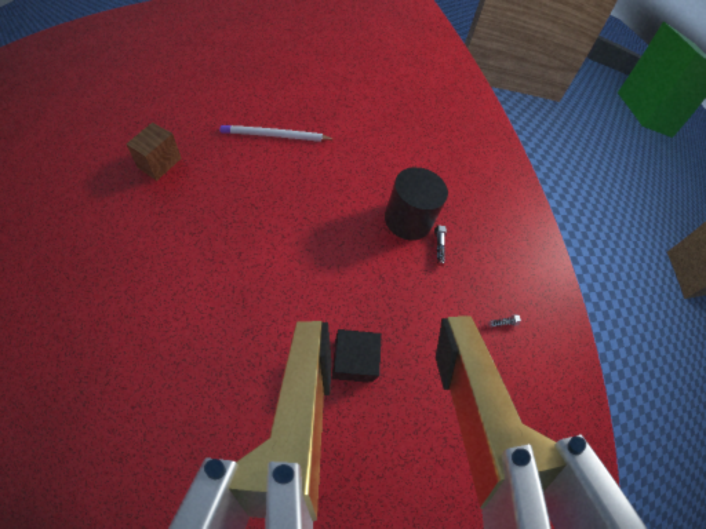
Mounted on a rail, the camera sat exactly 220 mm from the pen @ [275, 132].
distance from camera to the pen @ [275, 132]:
220 mm
